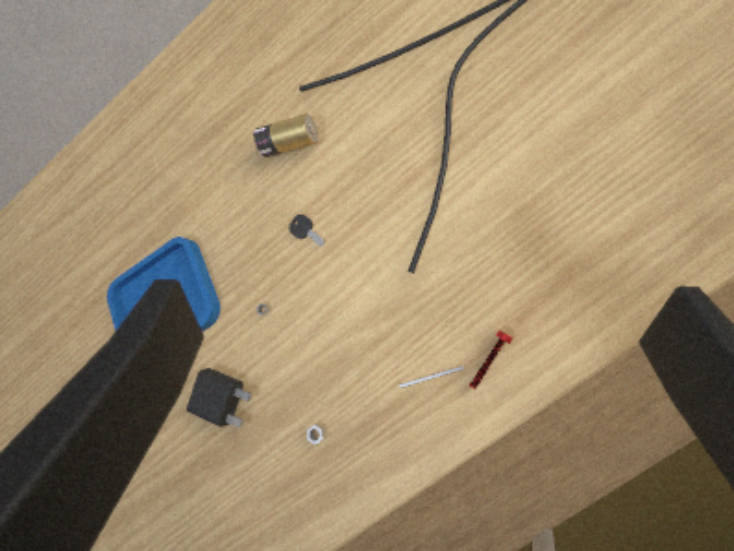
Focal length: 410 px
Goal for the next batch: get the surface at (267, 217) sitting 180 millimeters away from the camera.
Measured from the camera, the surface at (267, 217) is 381 millimeters away.
